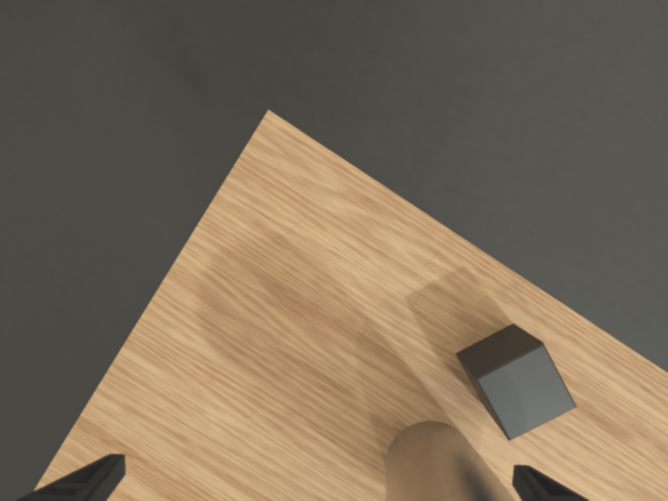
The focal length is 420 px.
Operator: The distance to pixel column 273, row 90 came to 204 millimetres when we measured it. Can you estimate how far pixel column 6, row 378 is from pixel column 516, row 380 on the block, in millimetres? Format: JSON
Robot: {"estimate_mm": 256}
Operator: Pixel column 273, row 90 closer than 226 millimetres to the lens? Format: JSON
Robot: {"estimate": true}
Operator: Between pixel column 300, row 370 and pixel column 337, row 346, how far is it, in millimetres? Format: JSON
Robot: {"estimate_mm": 23}
